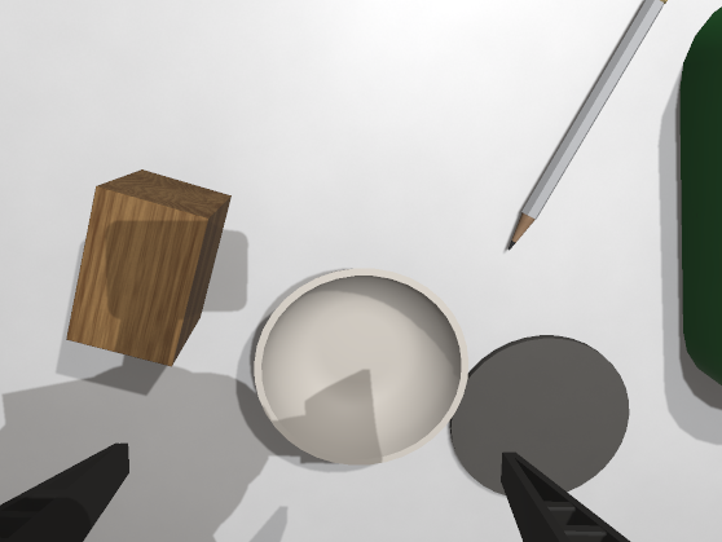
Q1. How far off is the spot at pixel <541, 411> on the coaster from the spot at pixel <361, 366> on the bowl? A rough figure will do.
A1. 9 cm

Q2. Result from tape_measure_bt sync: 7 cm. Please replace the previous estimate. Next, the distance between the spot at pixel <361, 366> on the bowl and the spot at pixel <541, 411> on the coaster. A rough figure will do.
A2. 7 cm

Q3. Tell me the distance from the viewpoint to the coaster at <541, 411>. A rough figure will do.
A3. 22 cm

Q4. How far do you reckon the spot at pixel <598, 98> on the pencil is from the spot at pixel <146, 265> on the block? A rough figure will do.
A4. 15 cm

